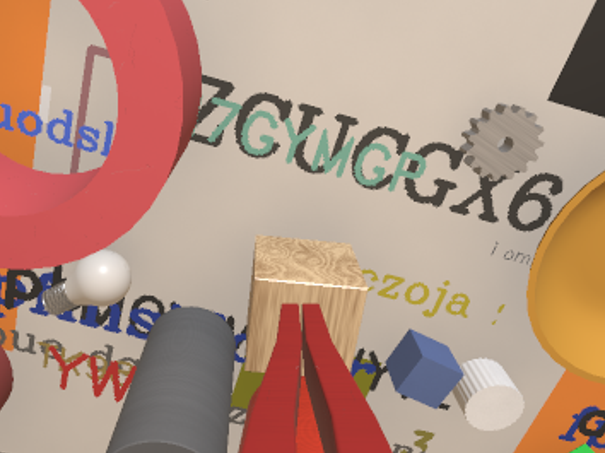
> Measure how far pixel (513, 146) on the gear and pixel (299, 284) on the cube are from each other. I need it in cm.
9.5cm
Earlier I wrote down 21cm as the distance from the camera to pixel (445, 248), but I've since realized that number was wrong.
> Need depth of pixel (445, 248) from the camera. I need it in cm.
21.9cm
